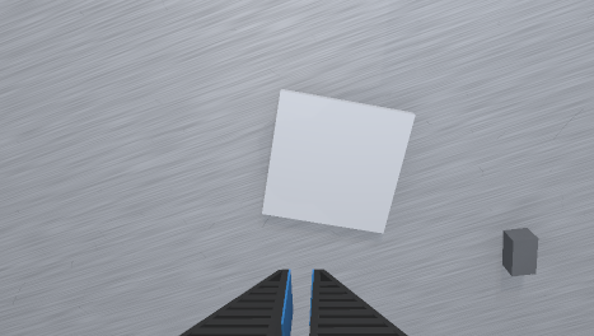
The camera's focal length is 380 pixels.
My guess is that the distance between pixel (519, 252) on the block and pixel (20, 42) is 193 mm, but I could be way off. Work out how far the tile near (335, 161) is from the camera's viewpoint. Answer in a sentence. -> It's roughly 281 mm from the lens.
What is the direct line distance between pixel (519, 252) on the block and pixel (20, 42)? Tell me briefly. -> Approximately 395 mm.
